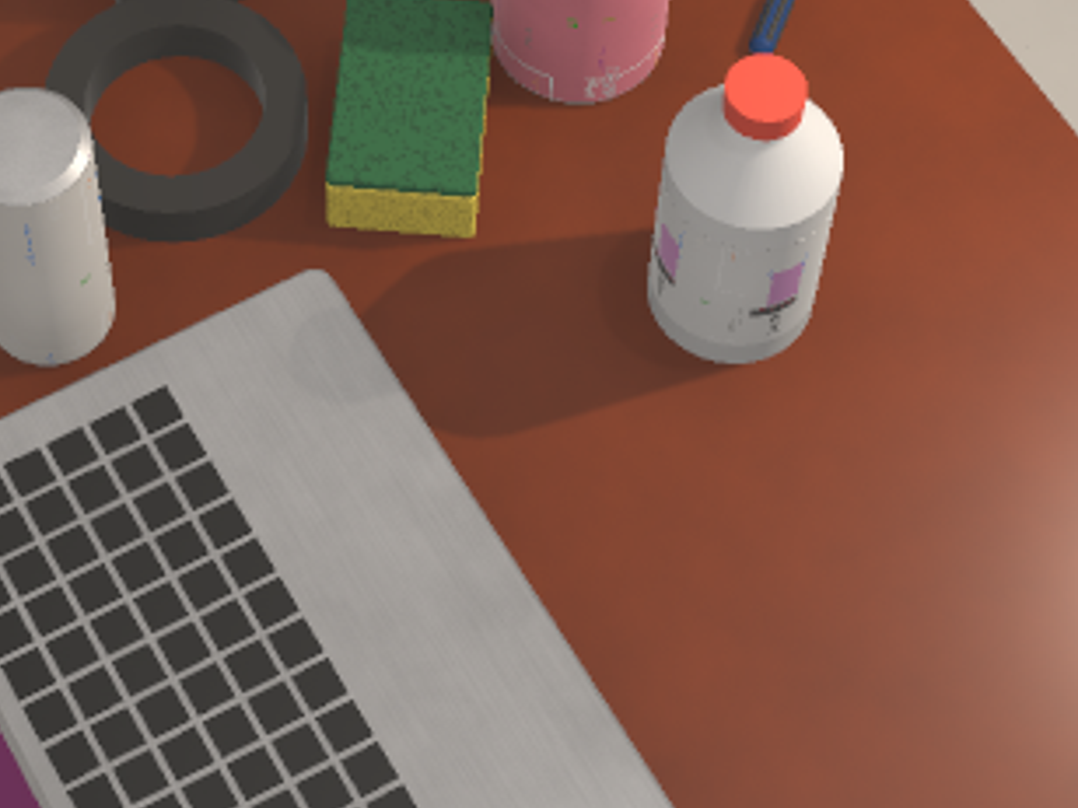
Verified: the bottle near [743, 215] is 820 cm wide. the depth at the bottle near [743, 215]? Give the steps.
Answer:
820 cm can't be right, so I'll go by the picture.
Real size ≈ 6.4 cm
Edge pixels: (659, 189), (827, 226)
Apparent size = √((827 - 659)² + (226 - 189)²) = 172 px
Focal length ≈ 3180 px
Depth = focal length × real size / apparent size = 3180 × 6.4 / 172 = 118.3 cm
